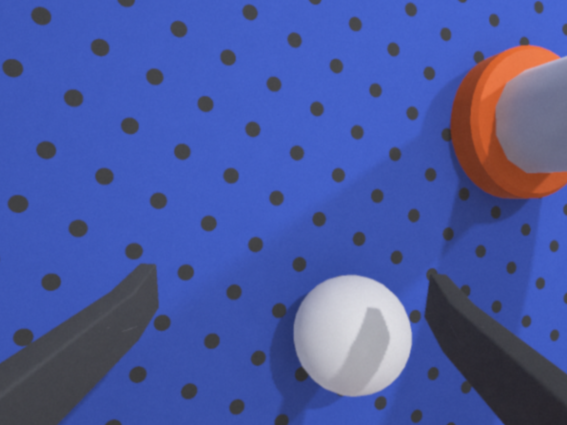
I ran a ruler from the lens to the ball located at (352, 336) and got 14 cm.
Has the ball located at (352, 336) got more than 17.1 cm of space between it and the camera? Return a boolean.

False

